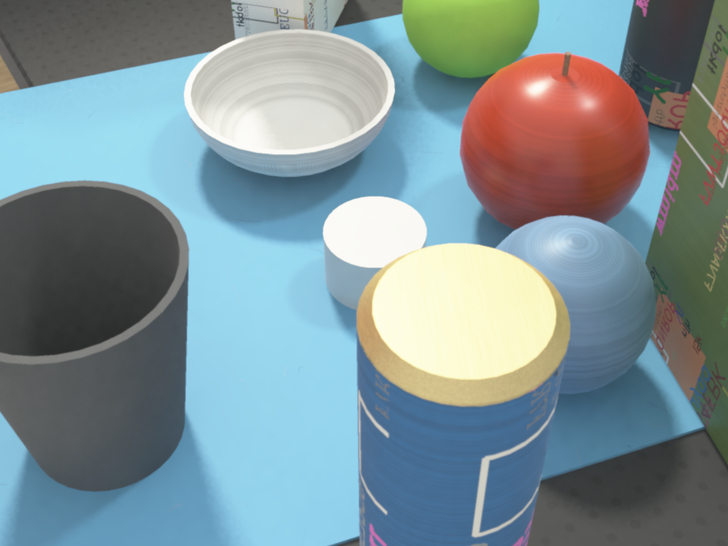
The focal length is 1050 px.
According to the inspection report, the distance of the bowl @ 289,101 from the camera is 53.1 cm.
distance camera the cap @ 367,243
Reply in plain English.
The depth is 42.6 cm.
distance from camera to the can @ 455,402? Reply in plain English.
The depth is 24.2 cm.
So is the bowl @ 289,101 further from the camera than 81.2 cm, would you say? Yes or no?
no
